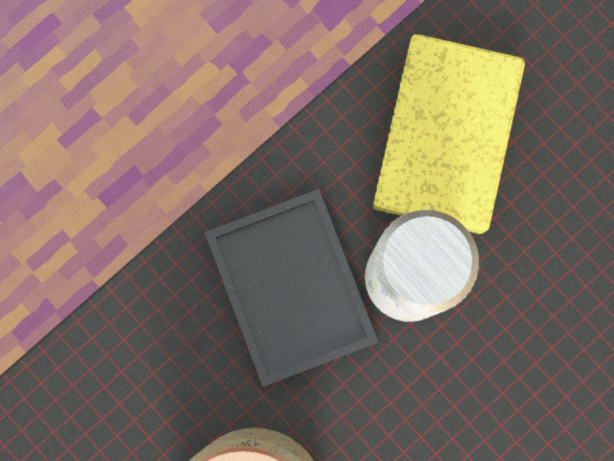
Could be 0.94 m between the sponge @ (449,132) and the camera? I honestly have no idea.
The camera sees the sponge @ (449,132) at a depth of 0.81 m.
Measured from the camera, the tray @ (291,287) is 0.83 m away.
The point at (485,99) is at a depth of 0.81 m.
